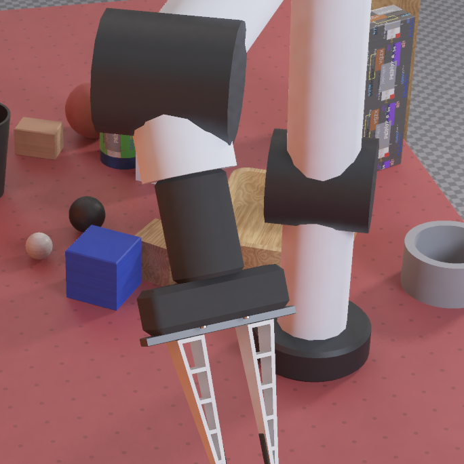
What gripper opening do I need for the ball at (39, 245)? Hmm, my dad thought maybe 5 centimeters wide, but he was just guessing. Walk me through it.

Depth: about 181.1 cm
Edges: (26, 246), (51, 246)
Apparent span = 51 - 26 = 25 px
Focal length: about 1720 px
Physical span = depth * apparent span / focal length = 181.1 * 25 / 1720 = 2.6 cm
